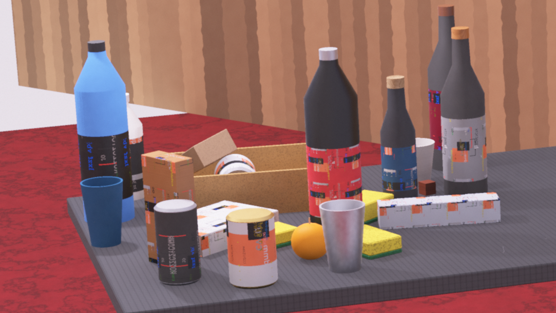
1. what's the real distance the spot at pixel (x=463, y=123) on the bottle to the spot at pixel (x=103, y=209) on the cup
approx. 2 feet
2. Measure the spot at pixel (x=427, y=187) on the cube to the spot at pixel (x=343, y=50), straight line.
approx. 13 feet
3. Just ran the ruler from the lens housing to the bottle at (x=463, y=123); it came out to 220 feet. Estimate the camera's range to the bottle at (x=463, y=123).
About 11 feet, going by the photo. Is 220 feet a typo?
